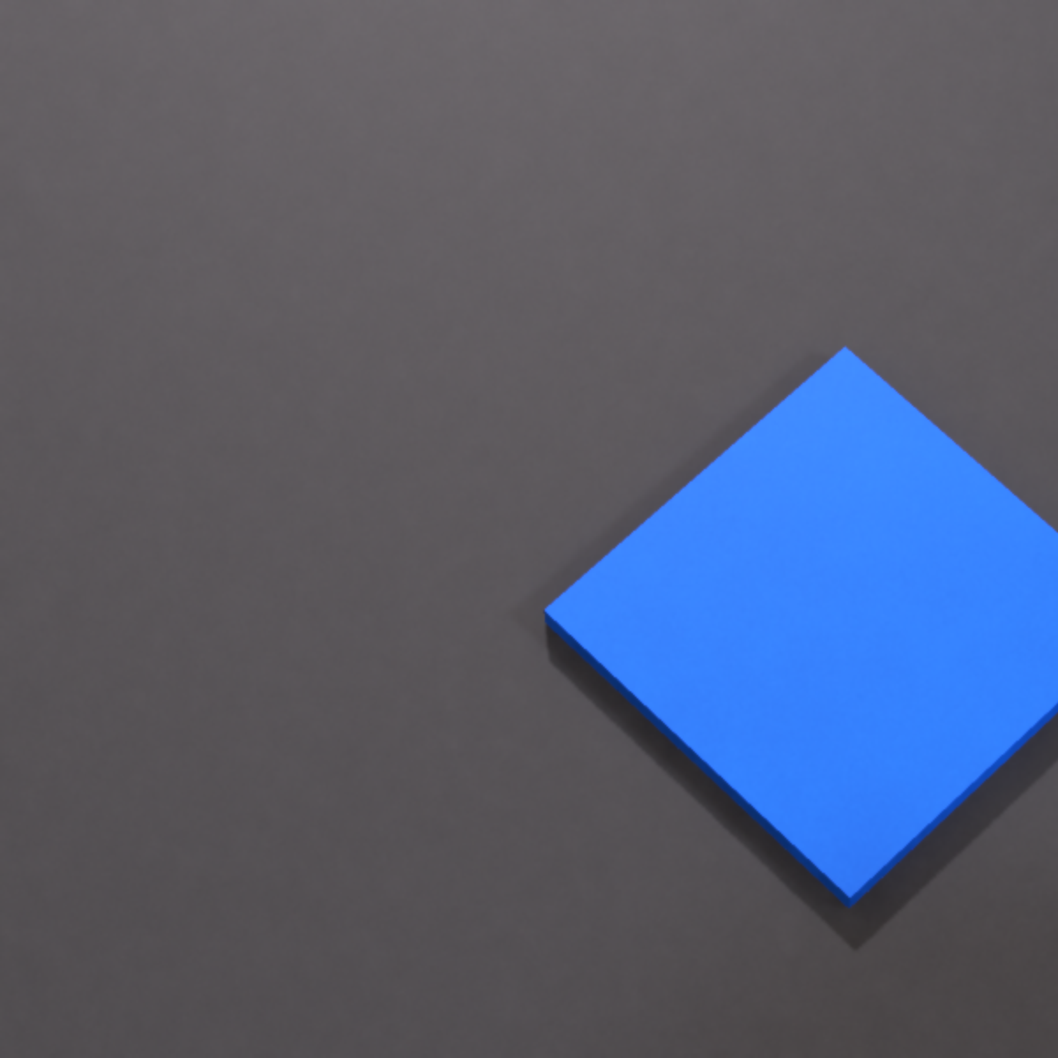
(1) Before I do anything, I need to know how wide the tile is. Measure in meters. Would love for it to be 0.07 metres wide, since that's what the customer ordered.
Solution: 0.05 metres
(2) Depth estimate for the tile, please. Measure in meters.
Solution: 0.47 metres
